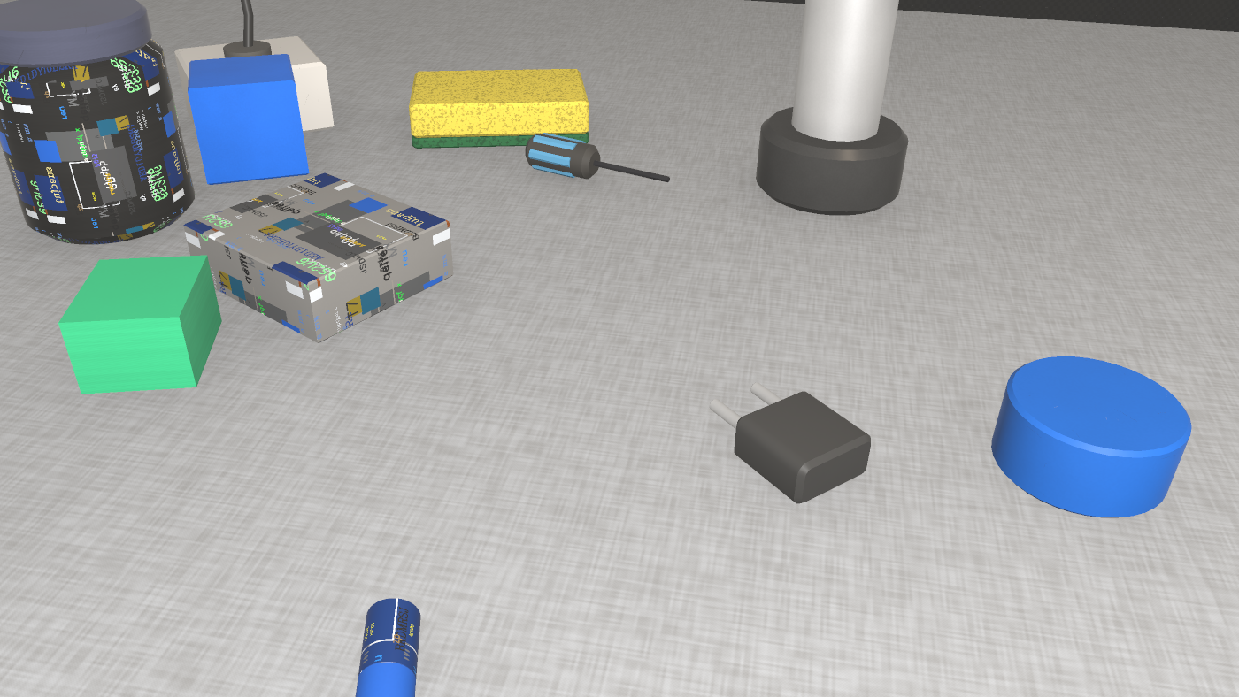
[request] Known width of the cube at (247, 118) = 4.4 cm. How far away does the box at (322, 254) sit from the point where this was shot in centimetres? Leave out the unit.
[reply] 34.4
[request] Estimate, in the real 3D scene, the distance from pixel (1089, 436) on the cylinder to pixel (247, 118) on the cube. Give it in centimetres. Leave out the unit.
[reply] 35.7
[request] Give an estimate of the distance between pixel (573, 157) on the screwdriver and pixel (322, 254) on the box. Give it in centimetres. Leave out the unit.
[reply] 14.6
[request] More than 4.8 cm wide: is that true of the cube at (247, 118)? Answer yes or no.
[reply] No.
